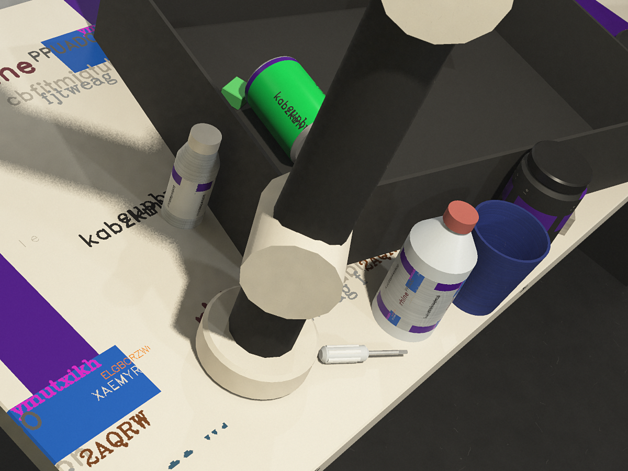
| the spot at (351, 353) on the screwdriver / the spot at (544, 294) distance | 159 cm. |
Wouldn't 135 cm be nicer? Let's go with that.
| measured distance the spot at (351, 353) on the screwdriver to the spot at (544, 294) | 159 cm. |
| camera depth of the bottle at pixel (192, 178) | 95 cm. |
